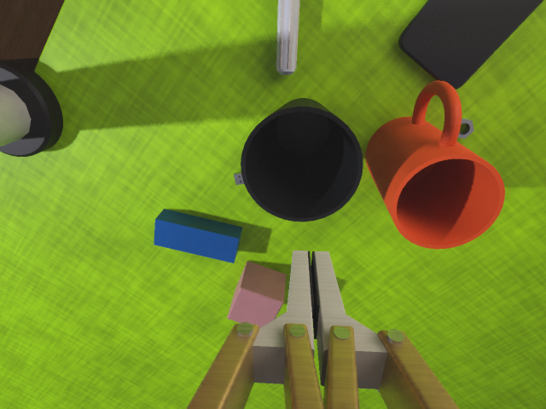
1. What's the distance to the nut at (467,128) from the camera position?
11.6 inches
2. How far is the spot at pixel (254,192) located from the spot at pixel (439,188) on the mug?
6.7 inches
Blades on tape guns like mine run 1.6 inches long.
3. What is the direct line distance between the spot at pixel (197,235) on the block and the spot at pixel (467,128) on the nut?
11 inches
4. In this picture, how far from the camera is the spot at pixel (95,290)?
17 inches
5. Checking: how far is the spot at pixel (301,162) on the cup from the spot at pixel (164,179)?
5.9 inches
